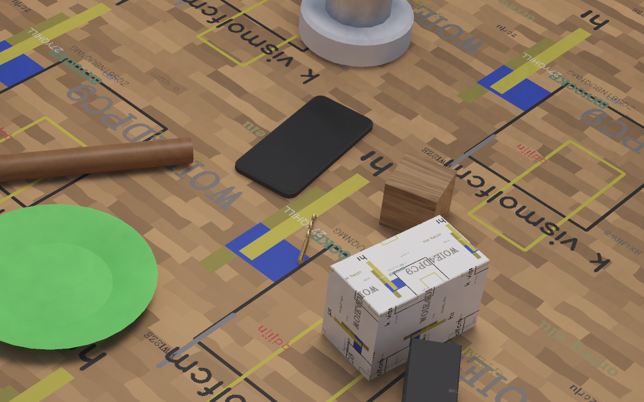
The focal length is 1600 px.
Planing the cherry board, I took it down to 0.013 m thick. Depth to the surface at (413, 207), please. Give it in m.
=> I'd say 1.44 m.
